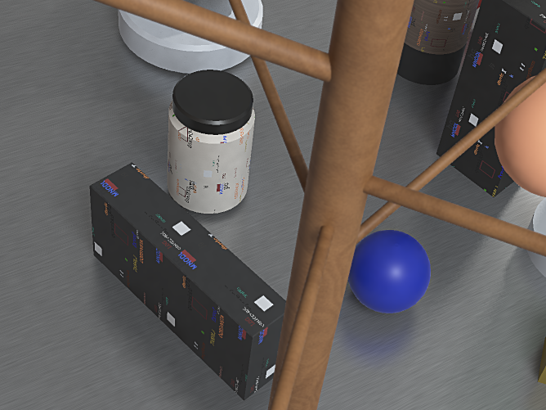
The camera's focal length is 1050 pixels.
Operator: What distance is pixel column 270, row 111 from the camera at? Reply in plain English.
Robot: Estimated at 989 millimeters.
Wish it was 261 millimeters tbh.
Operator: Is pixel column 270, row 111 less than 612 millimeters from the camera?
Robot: no
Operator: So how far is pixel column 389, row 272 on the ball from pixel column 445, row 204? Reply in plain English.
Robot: Roughly 428 millimeters.
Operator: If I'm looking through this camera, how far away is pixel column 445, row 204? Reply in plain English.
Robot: I'd say 374 millimeters.
